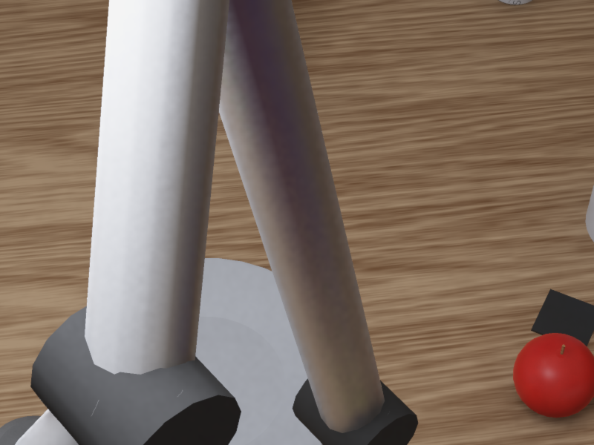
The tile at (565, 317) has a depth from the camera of 120.6 cm.
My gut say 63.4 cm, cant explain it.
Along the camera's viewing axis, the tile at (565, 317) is 120.6 cm out.
